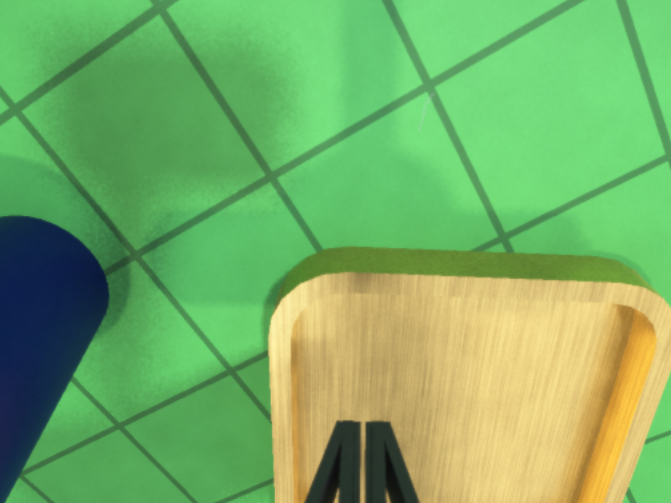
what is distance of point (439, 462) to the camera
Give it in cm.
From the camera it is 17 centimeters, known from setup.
17 centimeters
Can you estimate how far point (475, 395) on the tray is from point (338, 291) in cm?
roughly 5.9 centimeters
